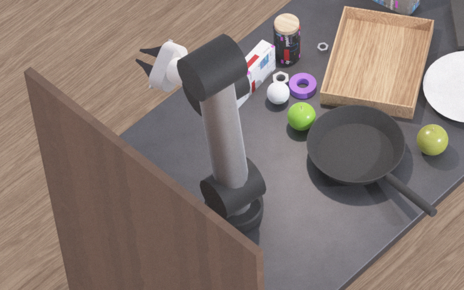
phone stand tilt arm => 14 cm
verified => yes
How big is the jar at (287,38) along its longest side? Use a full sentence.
The span of the jar at (287,38) along its longest direction is 13 cm.

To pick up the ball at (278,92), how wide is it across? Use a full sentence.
The physical width of the ball at (278,92) comes out to 6 cm.

